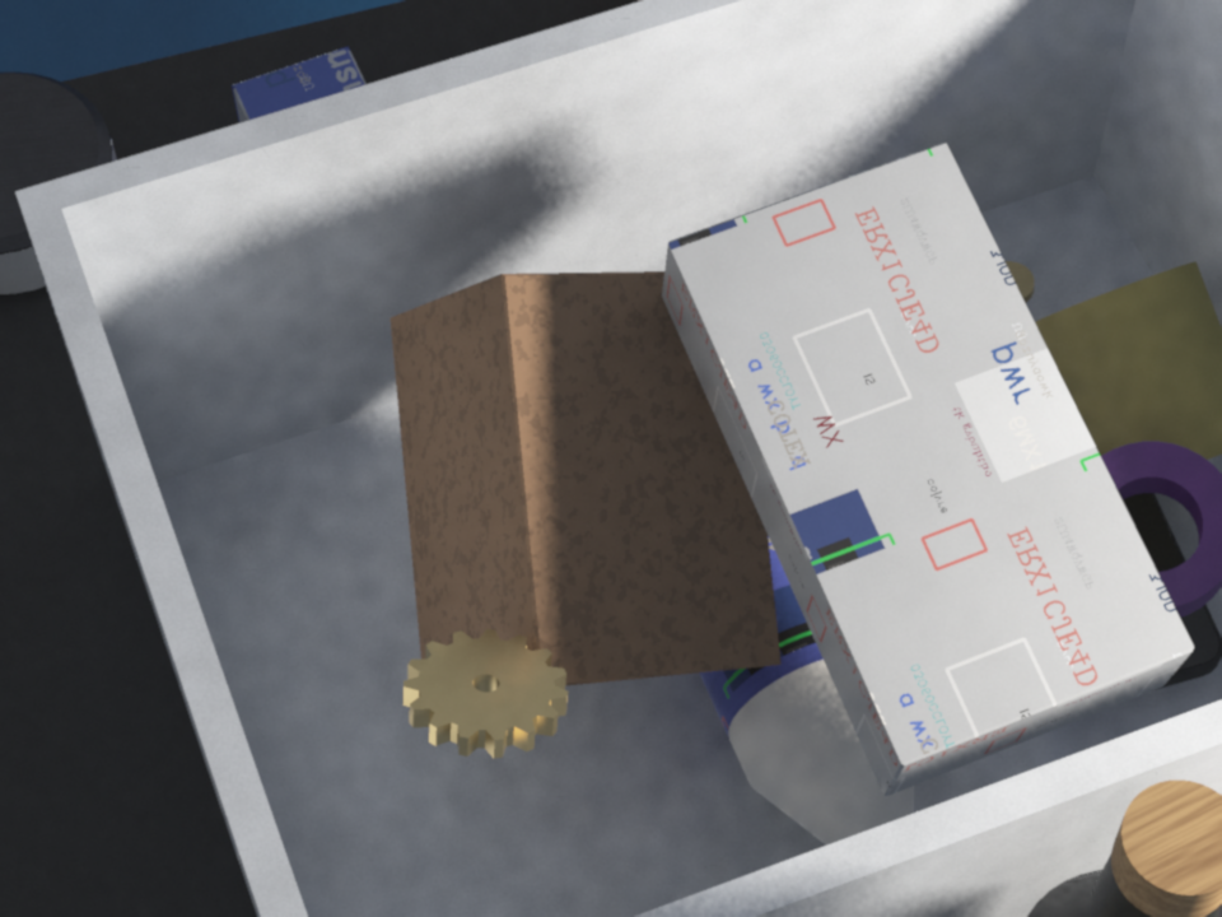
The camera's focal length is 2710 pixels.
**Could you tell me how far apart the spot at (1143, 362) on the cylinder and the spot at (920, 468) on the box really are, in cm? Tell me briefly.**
About 15.2 centimetres.

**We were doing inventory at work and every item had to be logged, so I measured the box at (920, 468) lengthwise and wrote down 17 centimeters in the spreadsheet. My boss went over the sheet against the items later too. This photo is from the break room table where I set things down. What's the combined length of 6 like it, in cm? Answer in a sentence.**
Going by the figure you gave, it's 102 centimetres.

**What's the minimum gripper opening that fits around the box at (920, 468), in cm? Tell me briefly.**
9.4 centimetres

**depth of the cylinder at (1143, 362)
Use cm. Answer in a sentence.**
It's 87.9 centimetres away.

